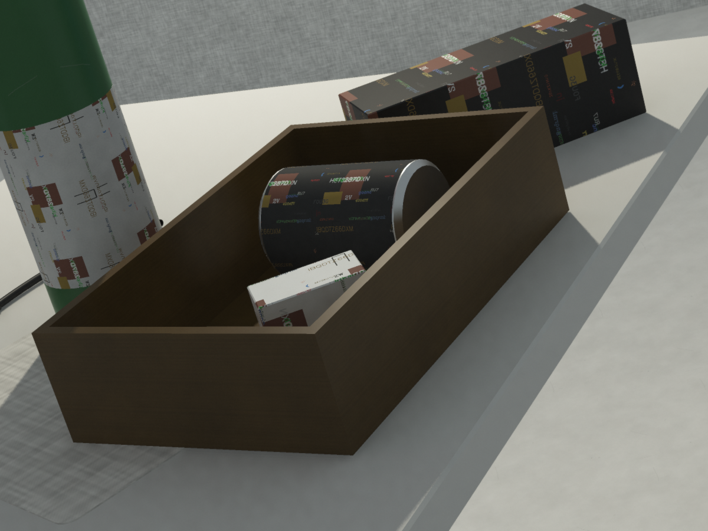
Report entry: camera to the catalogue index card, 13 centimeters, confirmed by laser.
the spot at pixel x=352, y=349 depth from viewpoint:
96.7 centimeters
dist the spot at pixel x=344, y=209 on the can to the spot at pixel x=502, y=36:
27.2 centimeters
